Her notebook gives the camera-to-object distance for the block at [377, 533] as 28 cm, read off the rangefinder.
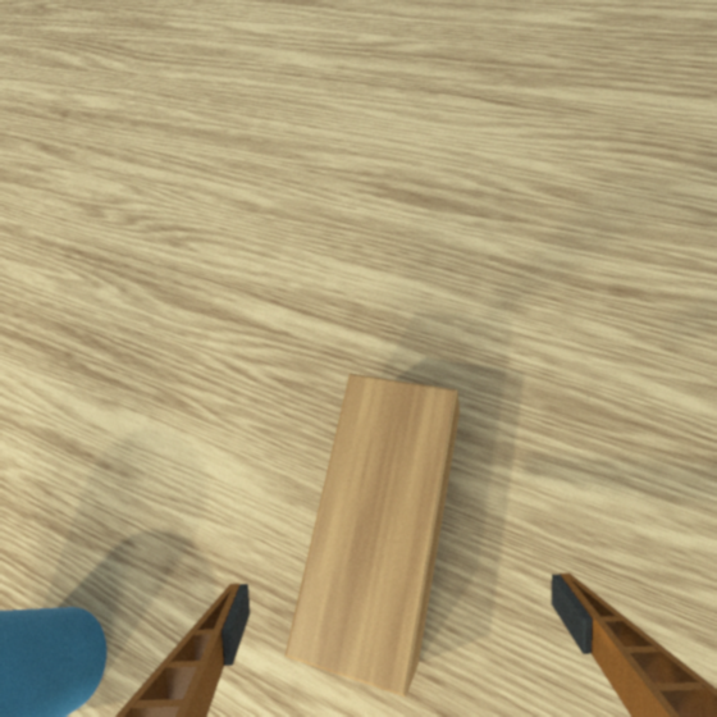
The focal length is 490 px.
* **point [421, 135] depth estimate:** 44 cm
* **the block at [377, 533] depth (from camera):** 28 cm
